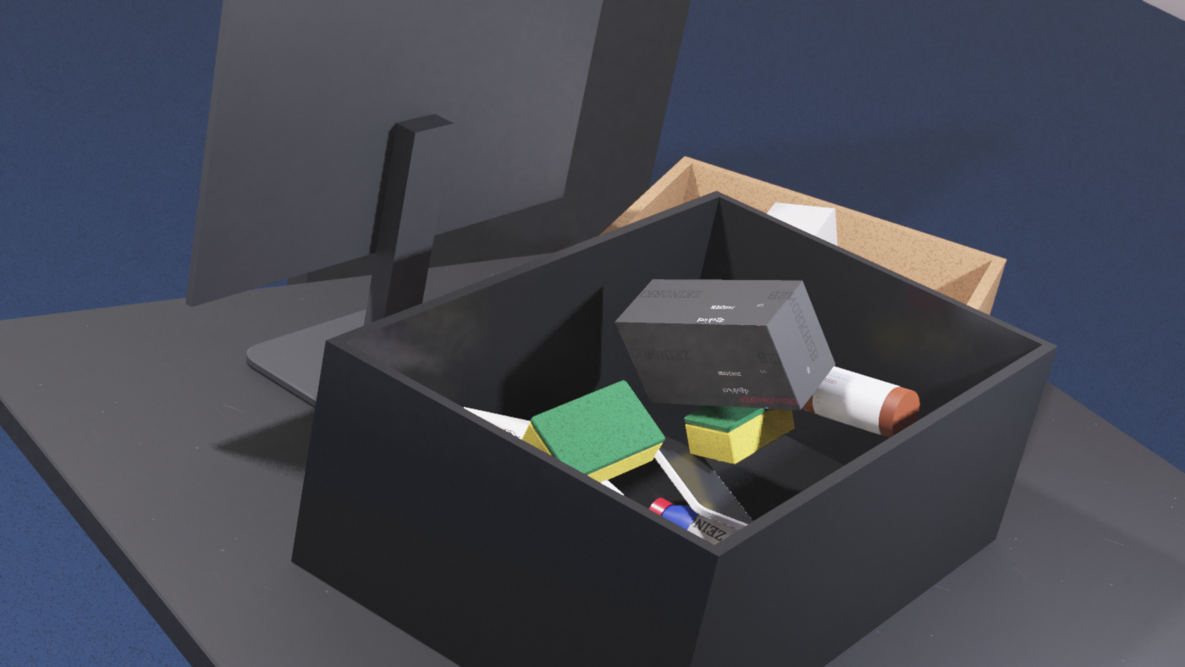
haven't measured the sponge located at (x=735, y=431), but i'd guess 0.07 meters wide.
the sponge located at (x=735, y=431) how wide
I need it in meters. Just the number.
0.05
